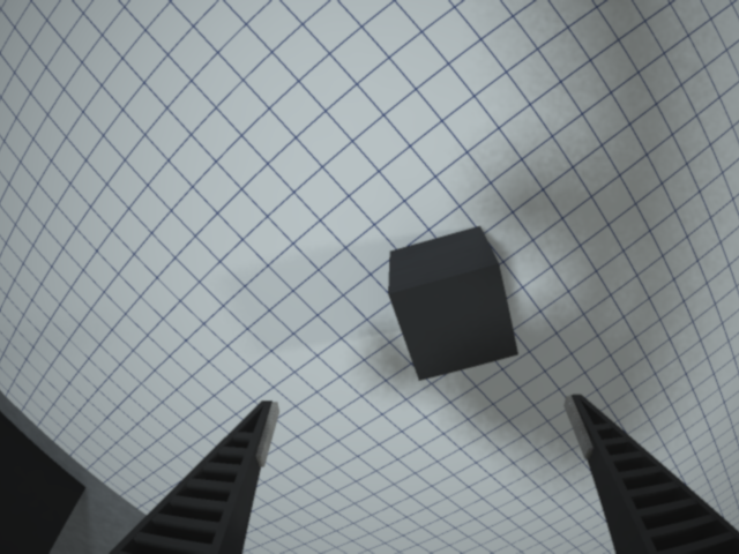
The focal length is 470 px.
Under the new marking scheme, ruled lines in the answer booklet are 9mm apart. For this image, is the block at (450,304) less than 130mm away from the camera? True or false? False
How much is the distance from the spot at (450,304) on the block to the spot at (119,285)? Roughly 183mm in a straight line.
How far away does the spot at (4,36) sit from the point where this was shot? Estimated at 179mm.
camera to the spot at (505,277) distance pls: It's roughly 225mm from the lens.
